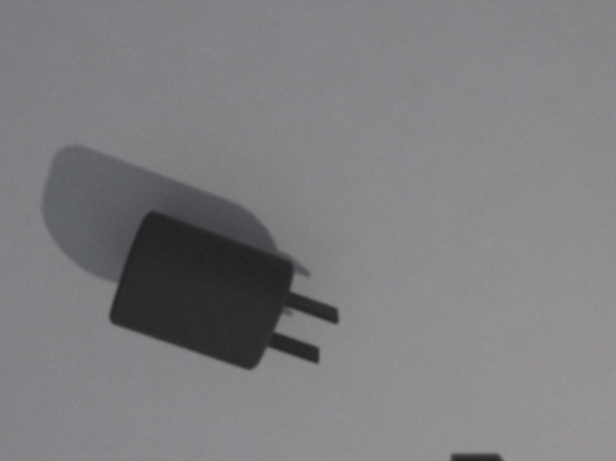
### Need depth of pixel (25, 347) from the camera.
188 millimetres

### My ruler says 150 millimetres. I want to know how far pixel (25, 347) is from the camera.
150 millimetres

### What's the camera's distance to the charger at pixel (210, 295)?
126 millimetres

